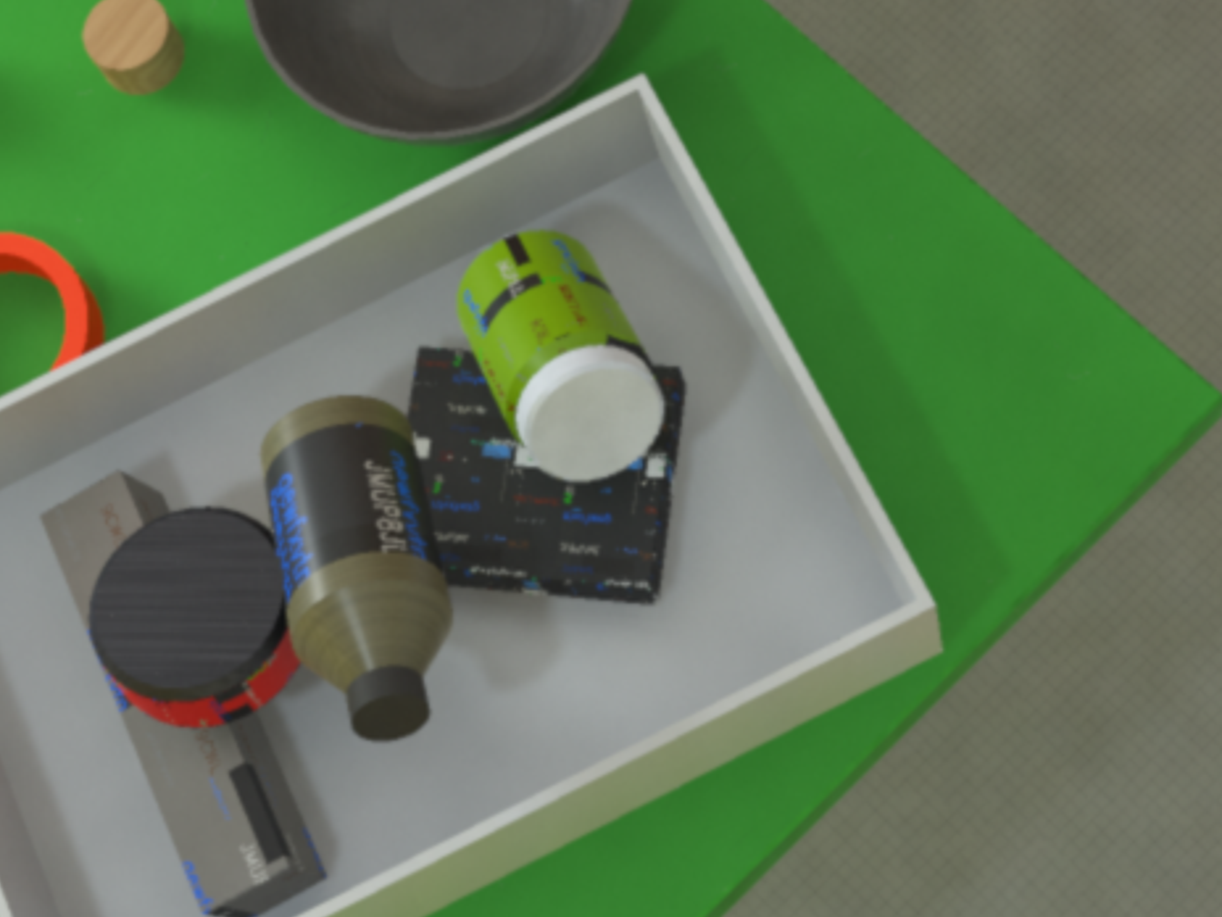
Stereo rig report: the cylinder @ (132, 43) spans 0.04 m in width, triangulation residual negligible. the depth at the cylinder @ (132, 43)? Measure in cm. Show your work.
Actual size ≈ 4.0 cm (from the question)
Edge pixels: (97, 67), (170, 19)
Apparent size = √((170 - 97)² + (67 - 19)²) = 87 px
Focal length ≈ 2790 px
Depth = focal length · actual size / apparent size = 2790 · 4.0 / 87 = 128.3 cm
